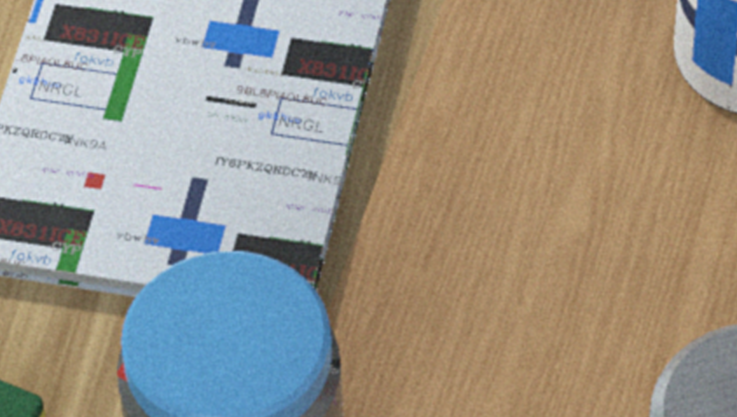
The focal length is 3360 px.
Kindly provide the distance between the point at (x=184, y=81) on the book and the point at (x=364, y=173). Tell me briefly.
roughly 79 mm
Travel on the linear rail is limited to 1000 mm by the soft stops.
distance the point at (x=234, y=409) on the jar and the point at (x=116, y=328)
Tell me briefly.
Roughly 174 mm.
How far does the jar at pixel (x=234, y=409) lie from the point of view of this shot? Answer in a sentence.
The camera is 1061 mm from the jar at pixel (x=234, y=409).
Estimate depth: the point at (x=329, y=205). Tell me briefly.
Close to 1245 mm.
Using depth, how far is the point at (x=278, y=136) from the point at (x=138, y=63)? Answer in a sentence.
I get 65 mm.
